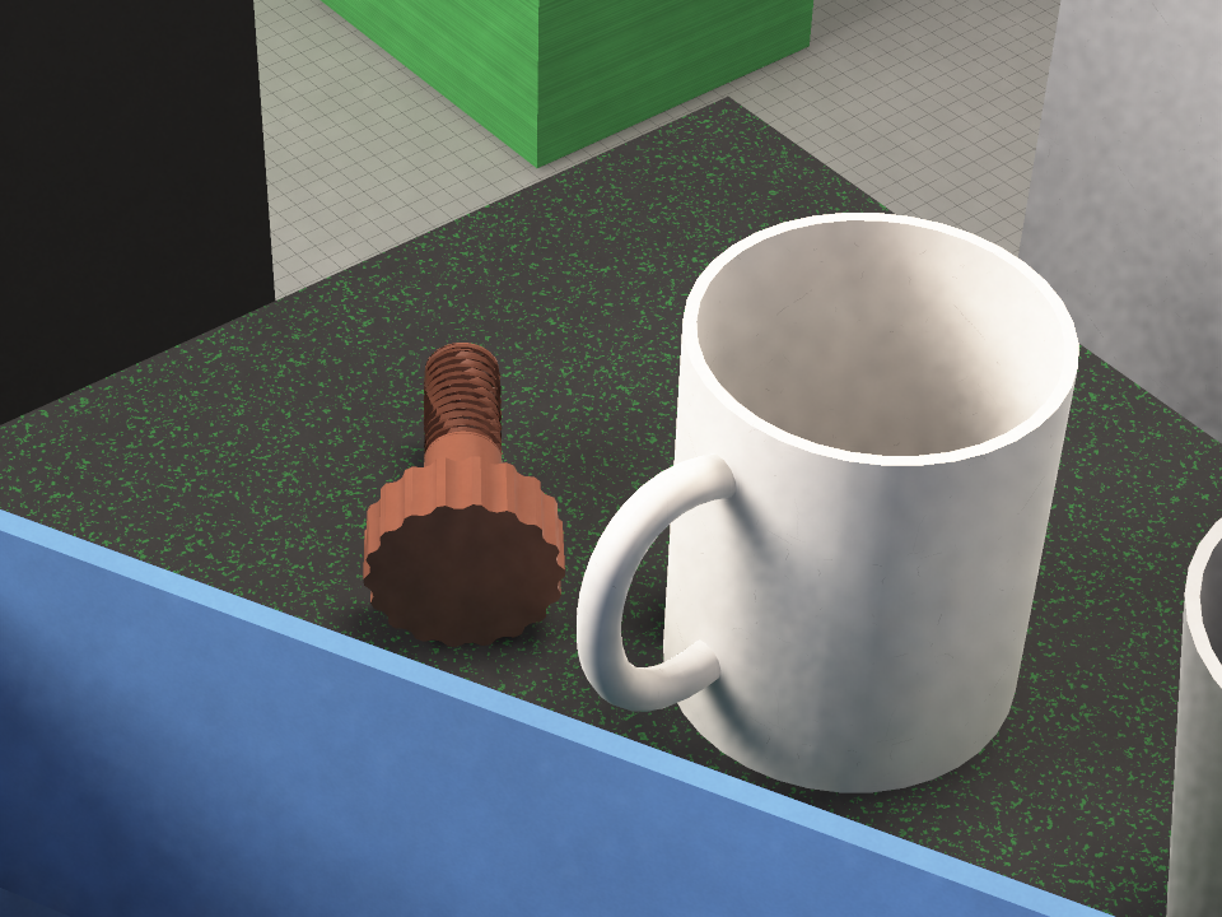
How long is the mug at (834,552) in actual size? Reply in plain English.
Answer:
That's around 134 mm.
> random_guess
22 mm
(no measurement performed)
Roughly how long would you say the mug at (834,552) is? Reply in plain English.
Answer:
134 mm.
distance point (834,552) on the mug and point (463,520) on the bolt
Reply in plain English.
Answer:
They're about 98 mm apart.
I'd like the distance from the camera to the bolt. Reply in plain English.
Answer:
618 mm.
